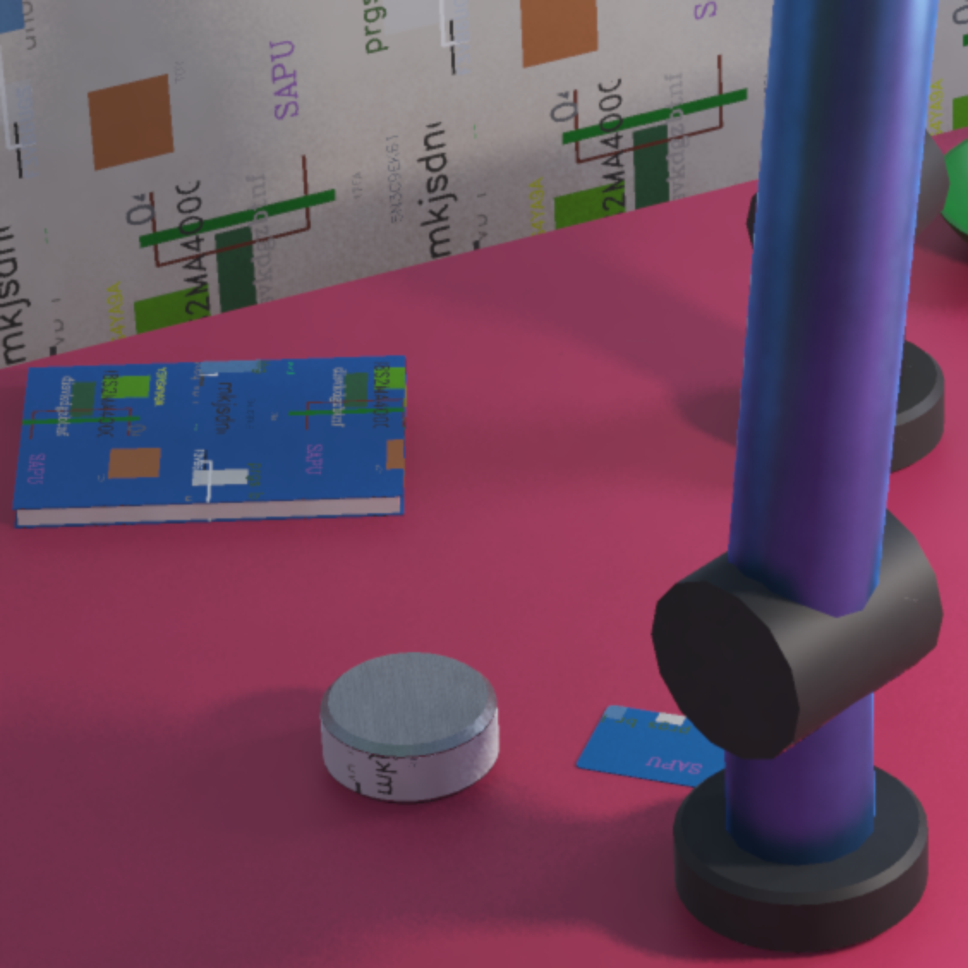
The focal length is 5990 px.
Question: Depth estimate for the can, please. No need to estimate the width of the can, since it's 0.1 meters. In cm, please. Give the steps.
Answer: Real span = 10.0 cm (your figure)
Opposite edges: (321, 727), (496, 727)
Span in the image = 496 - 321 = 175 px
Distance from the camera = focal length * real span / span in the image = 5990 * 10.0 / 175 = 342.3 cm
